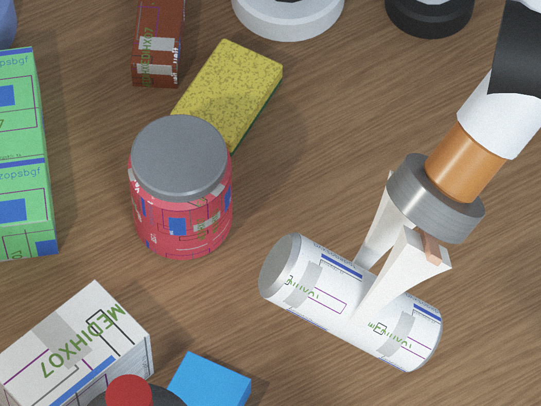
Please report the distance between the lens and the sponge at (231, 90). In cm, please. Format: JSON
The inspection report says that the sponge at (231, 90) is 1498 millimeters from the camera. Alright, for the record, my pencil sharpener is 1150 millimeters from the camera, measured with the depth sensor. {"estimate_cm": 149.8}
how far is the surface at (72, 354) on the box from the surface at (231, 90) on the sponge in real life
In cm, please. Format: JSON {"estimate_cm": 32.4}
